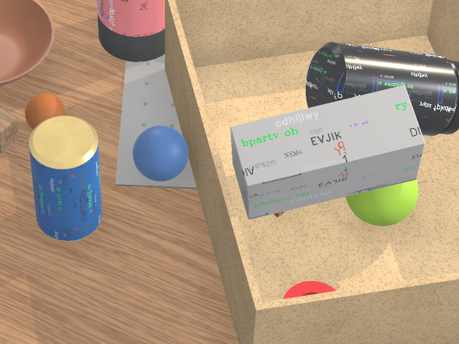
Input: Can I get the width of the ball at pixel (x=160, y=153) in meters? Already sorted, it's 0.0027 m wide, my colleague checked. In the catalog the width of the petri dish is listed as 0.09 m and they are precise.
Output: It looks closer to 0.05 m, so I'd double-check that 0.0027 m.
